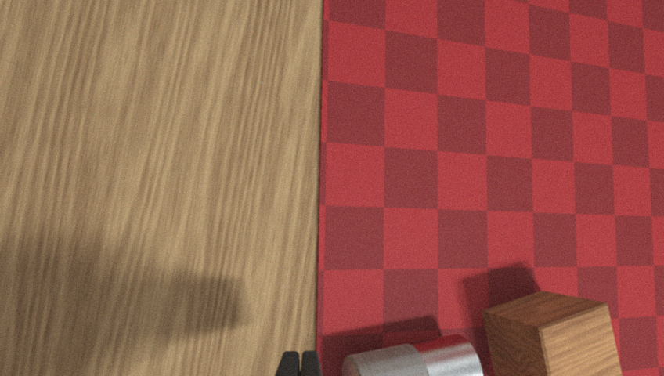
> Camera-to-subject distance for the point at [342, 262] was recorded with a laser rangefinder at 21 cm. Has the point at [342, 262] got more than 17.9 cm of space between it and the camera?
Yes
